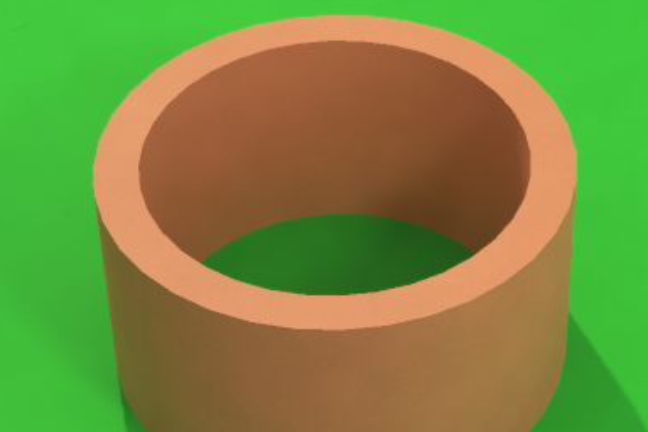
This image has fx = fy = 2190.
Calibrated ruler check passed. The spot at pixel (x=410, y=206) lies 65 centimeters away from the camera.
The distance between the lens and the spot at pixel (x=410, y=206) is 65 centimeters.
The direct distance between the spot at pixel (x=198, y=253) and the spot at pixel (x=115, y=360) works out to 4.5 centimeters.
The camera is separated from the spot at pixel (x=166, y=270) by 54.6 centimeters.
